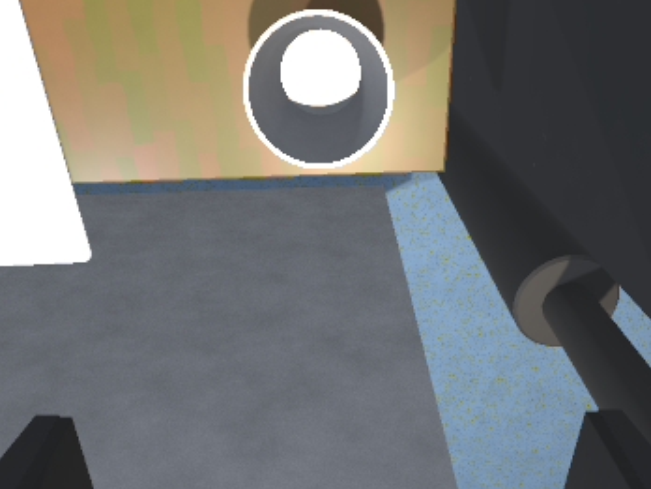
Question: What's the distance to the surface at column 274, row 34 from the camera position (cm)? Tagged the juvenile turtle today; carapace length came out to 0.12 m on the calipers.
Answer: 35.9 cm

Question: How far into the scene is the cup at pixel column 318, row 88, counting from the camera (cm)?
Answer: 44.2 cm

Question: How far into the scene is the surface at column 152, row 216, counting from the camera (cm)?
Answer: 112 cm

